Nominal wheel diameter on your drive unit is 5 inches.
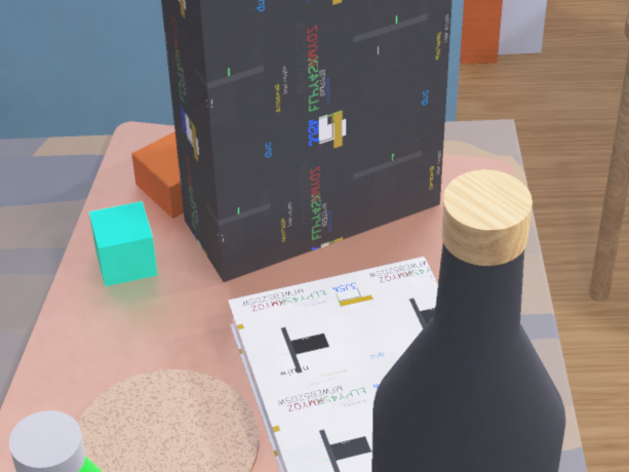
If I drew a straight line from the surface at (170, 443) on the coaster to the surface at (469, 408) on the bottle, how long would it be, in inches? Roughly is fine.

12 inches

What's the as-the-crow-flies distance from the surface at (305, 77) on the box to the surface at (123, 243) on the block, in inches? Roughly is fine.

6 inches

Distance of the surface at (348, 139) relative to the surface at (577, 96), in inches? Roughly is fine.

62 inches

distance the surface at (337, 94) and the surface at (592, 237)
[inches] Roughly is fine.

54 inches

